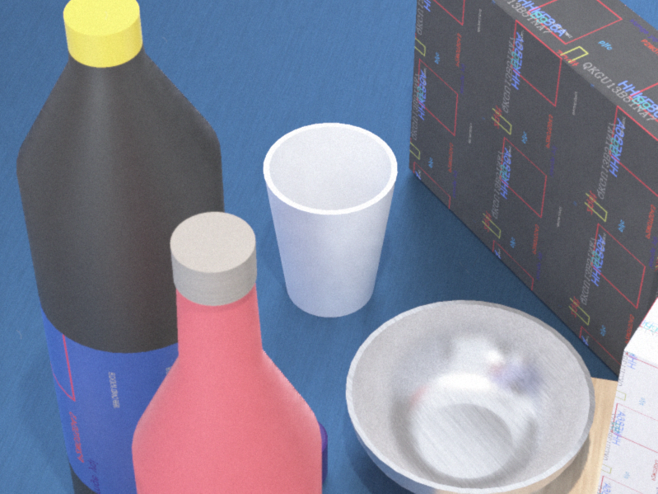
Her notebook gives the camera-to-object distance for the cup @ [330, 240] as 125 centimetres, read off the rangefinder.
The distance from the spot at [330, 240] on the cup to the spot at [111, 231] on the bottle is 33 centimetres.
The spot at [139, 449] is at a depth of 91 centimetres.
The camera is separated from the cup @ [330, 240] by 125 centimetres.
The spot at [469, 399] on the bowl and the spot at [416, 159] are 25 centimetres apart.
